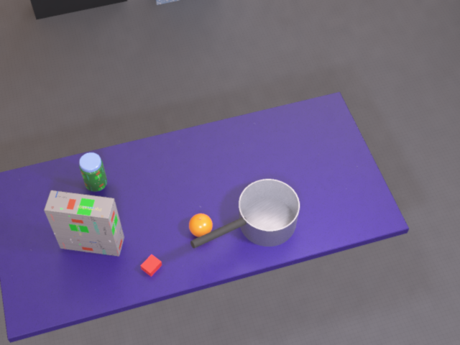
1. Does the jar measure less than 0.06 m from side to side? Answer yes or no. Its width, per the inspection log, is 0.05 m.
Yes.
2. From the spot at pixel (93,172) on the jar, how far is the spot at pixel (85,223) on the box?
0.17 m.
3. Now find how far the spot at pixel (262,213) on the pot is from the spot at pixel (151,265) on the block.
0.28 m.
